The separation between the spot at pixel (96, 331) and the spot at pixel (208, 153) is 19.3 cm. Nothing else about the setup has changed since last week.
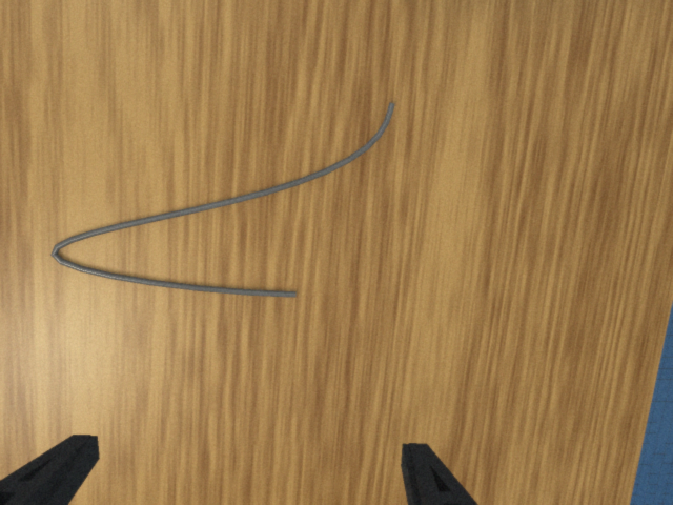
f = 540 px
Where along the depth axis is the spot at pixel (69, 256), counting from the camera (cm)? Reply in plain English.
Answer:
Depth: 47.6 cm.
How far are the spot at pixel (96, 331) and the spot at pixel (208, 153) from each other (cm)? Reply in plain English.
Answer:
It's 19.3 cm.
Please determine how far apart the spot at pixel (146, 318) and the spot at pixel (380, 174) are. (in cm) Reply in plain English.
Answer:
25.4 cm
